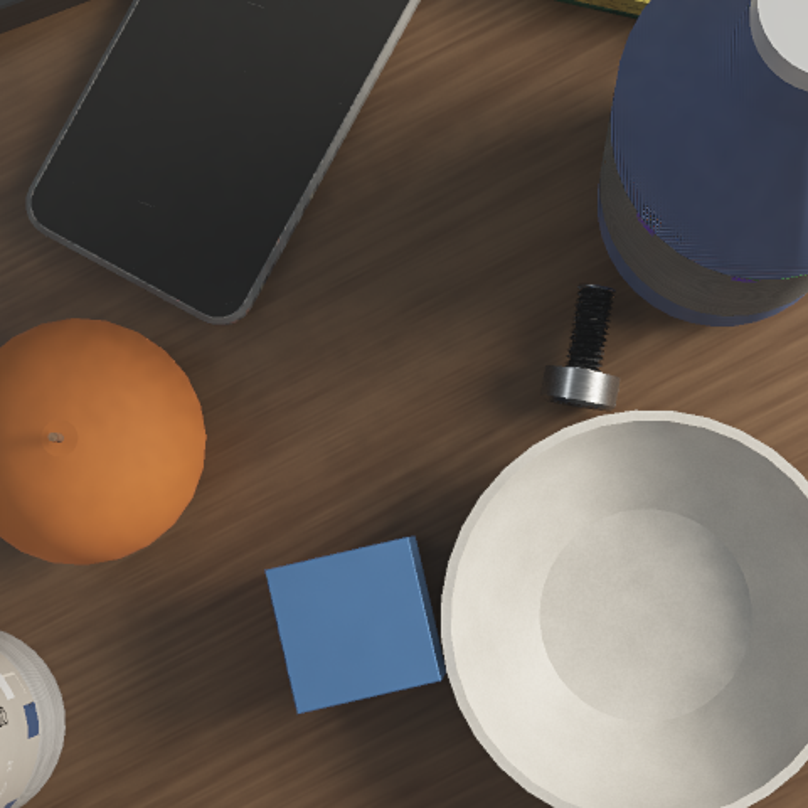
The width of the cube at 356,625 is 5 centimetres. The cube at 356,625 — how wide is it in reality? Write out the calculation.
Actual span ≈ 5.0 cm (your figure)
No estimate is needed, so the answer is 5.0 cm.
